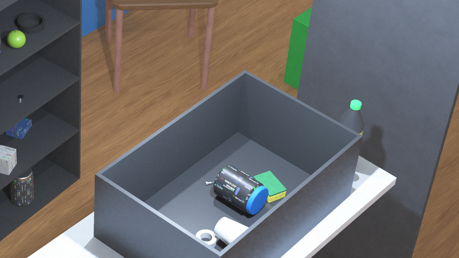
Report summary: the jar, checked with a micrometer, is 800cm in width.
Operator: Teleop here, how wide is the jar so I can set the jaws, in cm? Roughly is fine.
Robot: About 9cm, going by the photo. Is 800cm a typo?
